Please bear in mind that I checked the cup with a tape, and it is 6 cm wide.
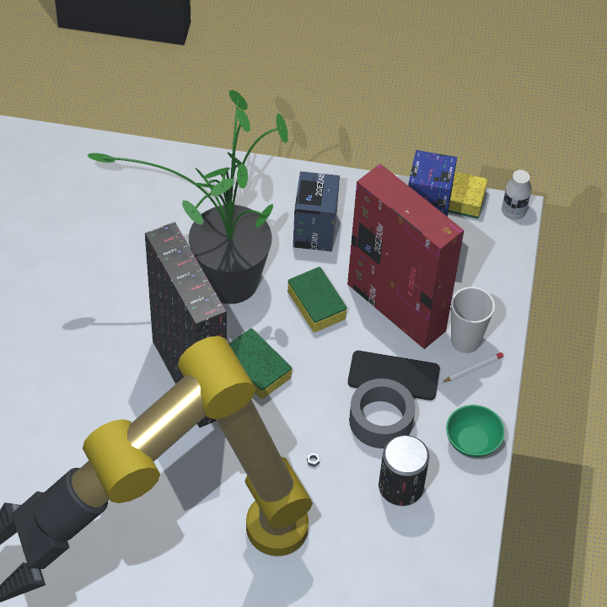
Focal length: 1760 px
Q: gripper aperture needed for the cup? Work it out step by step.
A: Physical span = 6.0 cm (given)
No estimate is needed, so the answer is 6.0 cm.
